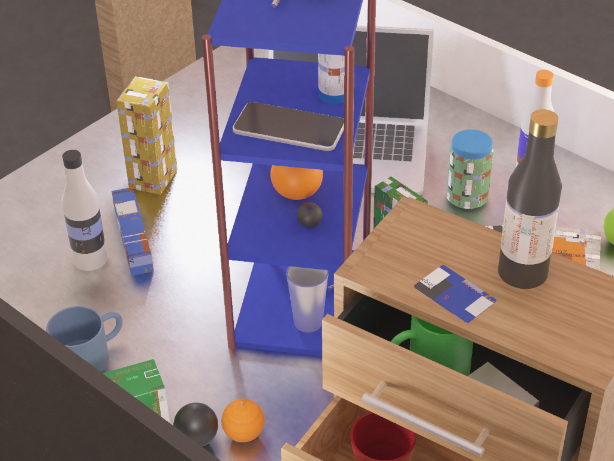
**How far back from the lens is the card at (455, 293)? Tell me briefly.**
It's roughly 1.46 m from the lens.

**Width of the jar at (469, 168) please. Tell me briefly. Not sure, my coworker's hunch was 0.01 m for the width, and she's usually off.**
I'd estimate 0.08 m.

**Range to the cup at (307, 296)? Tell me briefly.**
Close to 1.94 m.

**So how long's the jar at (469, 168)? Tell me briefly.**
Maybe 0.14 m.

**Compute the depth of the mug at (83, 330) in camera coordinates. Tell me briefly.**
The depth is 2 m.

